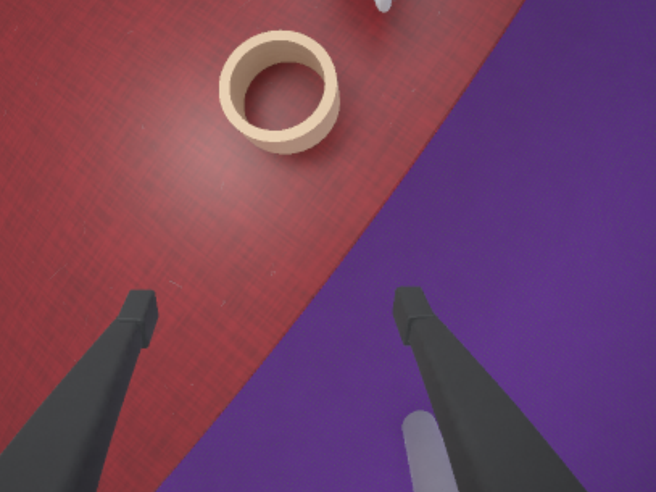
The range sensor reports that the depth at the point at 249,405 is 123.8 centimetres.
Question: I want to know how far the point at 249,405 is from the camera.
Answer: 123.8 centimetres.

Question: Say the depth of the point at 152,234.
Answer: 41.7 centimetres.

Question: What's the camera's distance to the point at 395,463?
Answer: 120.9 centimetres.

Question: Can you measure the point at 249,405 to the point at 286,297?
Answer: 93 centimetres.

